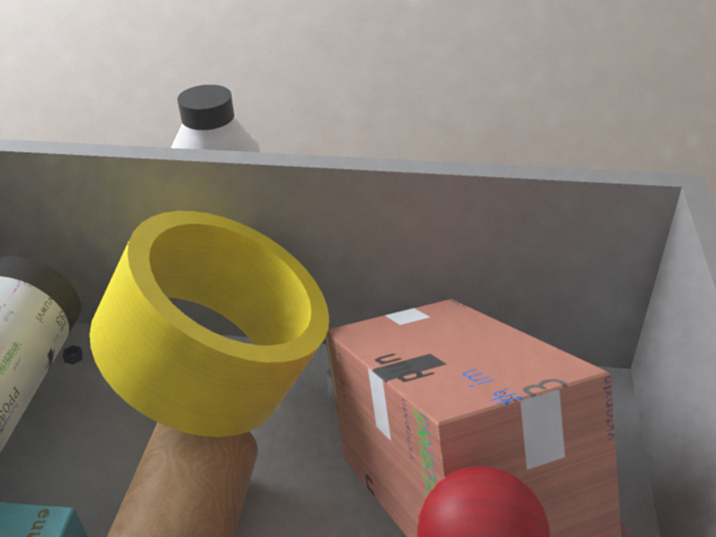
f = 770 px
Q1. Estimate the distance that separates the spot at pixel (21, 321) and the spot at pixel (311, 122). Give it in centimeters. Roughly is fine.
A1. approx. 52 centimetres

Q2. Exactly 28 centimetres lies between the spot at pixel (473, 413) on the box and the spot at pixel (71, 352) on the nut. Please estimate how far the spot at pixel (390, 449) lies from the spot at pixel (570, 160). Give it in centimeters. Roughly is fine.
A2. approx. 58 centimetres

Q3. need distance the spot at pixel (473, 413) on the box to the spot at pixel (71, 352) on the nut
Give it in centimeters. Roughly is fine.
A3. 28 centimetres

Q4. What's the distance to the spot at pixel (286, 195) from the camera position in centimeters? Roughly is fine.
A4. approx. 39 centimetres

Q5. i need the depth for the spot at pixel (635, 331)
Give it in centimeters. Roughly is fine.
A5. approx. 41 centimetres

